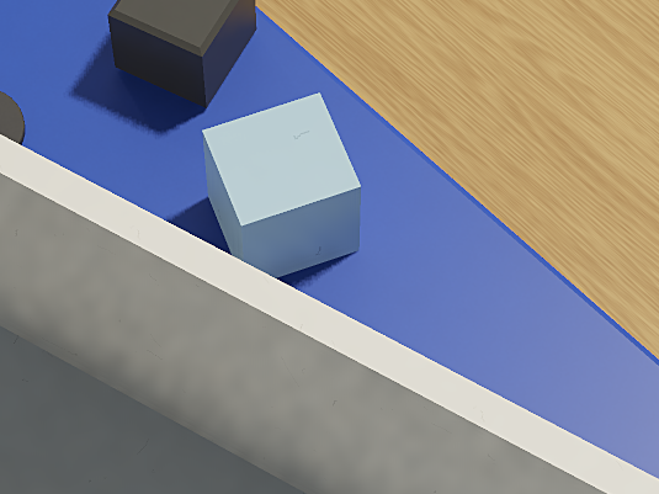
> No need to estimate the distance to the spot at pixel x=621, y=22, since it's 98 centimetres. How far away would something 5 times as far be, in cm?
490 centimetres.
